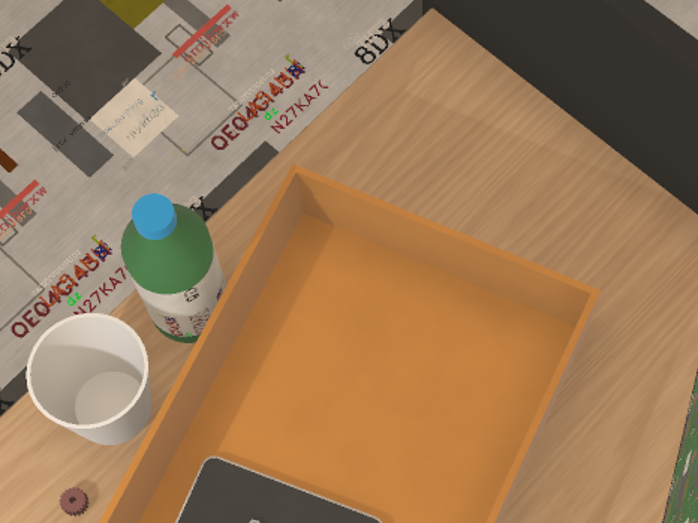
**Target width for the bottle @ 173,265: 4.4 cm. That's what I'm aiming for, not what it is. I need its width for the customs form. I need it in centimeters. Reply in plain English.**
For the bottle @ 173,265, the width is 6.4 cm.

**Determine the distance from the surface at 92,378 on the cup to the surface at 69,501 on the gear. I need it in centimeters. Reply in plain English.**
Between the surface at 92,378 on the cup and the surface at 69,501 on the gear, the distance is 10.4 cm.

